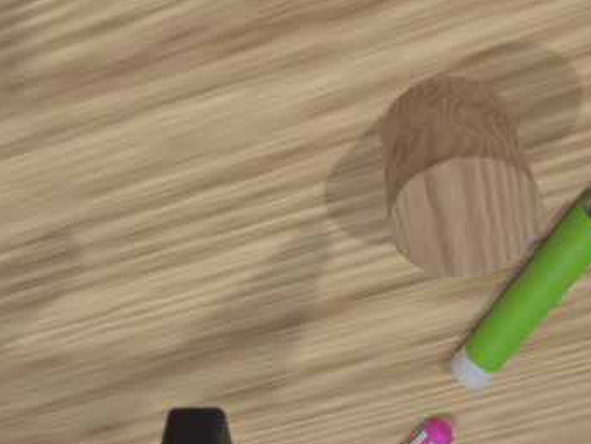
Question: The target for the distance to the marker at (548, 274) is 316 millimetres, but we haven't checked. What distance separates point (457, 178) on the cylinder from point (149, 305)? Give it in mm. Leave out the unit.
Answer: 161

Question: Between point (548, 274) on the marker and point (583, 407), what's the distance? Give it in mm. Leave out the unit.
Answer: 111

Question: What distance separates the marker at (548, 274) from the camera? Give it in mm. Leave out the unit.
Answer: 275

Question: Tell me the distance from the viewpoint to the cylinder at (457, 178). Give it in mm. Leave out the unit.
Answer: 206

